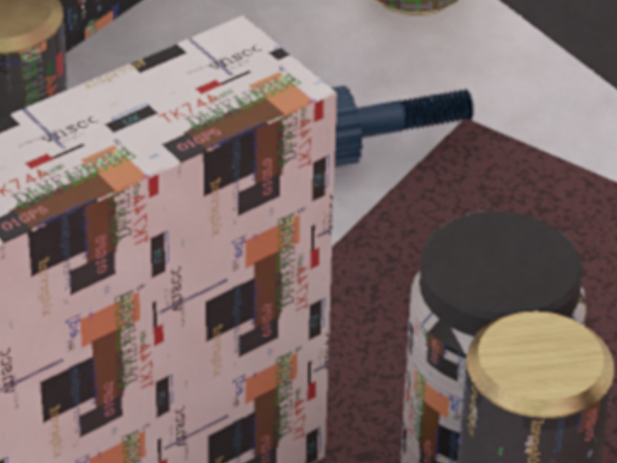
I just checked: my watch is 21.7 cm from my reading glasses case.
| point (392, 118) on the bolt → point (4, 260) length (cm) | 36.1 |
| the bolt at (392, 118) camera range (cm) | 112.3 |
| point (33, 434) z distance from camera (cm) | 86.1 |
